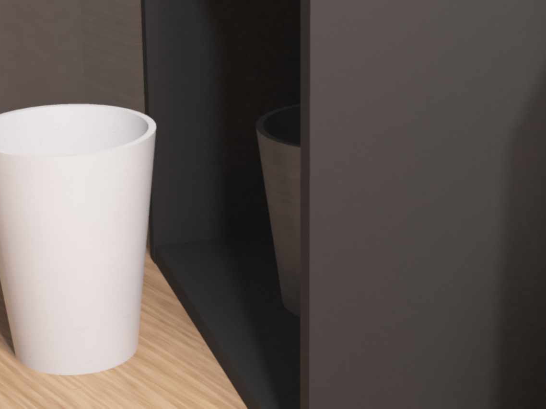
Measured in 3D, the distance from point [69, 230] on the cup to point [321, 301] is 14 cm.
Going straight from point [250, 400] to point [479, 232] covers 13 cm.
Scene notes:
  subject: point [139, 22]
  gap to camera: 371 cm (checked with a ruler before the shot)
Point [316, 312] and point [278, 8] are 25 cm apart.
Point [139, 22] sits 371 cm from the camera.
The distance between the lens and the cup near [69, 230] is 57 cm.
